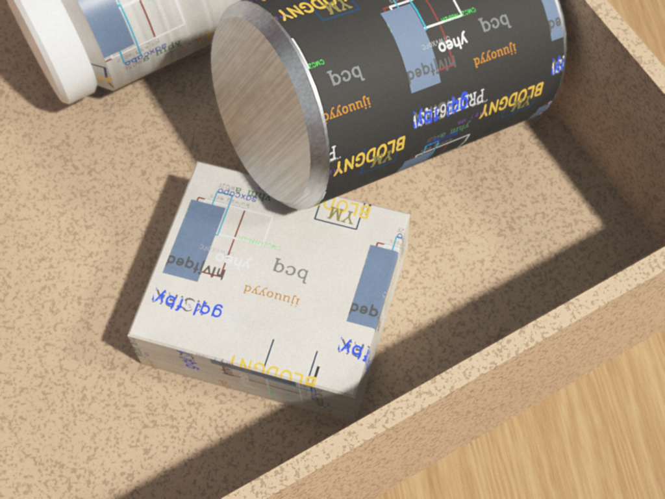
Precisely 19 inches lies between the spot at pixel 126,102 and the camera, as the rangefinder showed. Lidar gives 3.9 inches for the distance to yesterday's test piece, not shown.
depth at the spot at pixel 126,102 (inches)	19
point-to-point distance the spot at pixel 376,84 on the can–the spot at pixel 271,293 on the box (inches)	3.3
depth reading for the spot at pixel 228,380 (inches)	16.4
